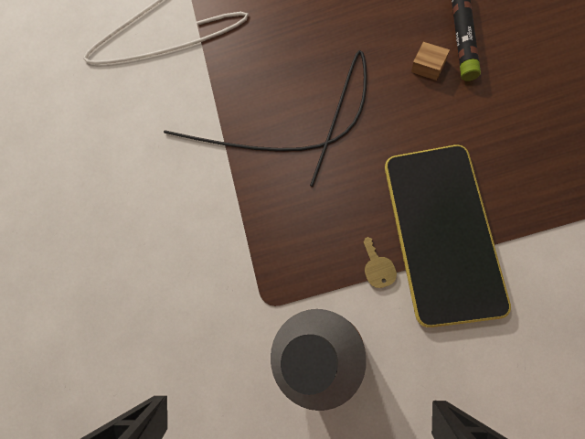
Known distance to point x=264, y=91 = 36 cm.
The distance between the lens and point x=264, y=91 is 36 cm.
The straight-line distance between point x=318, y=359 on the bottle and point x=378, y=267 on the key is 13.9 cm.
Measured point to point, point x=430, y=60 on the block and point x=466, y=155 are 8.7 cm apart.
